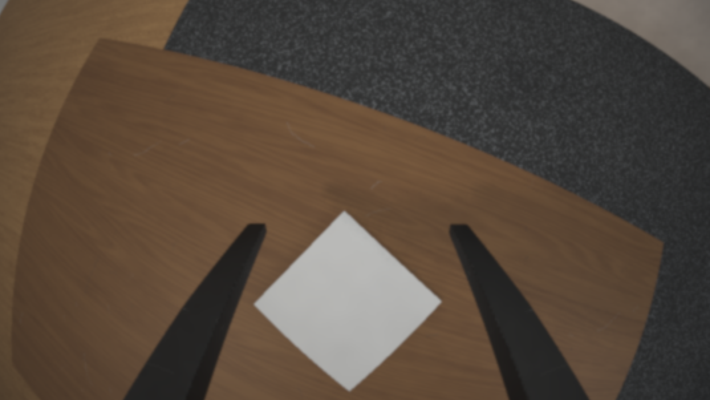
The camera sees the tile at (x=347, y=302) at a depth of 17.3cm.
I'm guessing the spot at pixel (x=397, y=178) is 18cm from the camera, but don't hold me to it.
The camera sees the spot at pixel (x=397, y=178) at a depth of 18.5cm.
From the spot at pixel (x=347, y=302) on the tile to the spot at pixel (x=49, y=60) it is 232.9cm.
